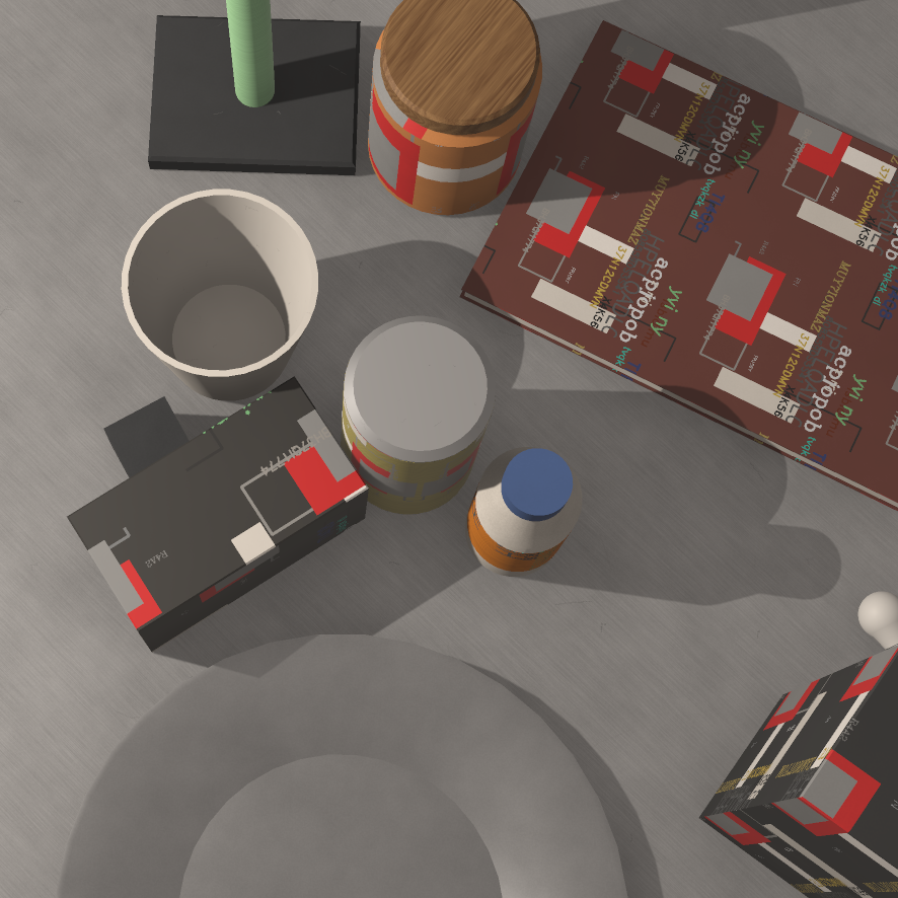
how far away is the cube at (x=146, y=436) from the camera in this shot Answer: The cube at (x=146, y=436) is at a depth of 0.899 metres.
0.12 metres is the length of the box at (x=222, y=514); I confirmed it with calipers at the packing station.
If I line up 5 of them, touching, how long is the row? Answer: That would be 0.6 metres.
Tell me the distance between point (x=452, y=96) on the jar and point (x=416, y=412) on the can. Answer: As the crow flies, point (x=452, y=96) on the jar to point (x=416, y=412) on the can is 0.149 metres.
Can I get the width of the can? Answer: For the can, the width is 0.062 metres.
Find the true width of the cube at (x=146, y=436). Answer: For the cube at (x=146, y=436), the width is 0.033 metres.
